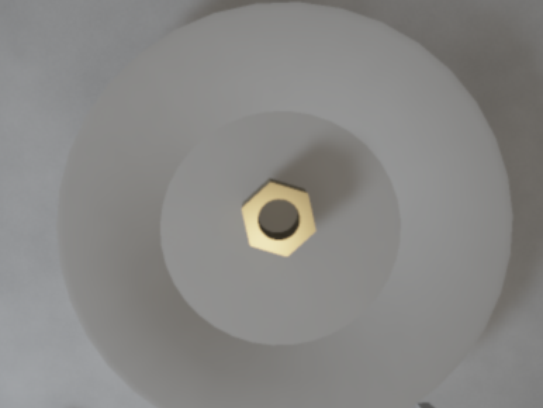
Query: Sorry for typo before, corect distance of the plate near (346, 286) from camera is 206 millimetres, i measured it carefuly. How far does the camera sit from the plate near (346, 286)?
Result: 206 millimetres
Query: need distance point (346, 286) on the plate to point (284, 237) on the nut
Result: 36 millimetres
